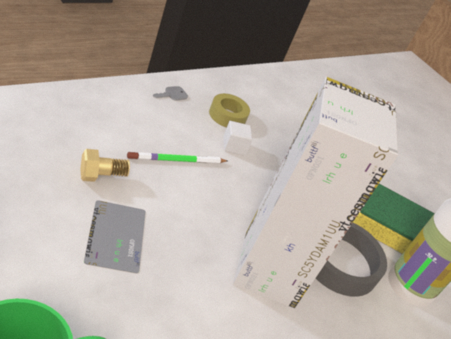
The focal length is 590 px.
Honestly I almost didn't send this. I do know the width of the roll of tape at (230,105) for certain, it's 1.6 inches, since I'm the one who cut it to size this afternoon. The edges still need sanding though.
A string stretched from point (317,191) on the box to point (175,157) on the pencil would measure 7.6 inches.
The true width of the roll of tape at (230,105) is 1.6 inches.
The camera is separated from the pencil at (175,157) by 21.9 inches.
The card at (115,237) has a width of 1.6 inches.
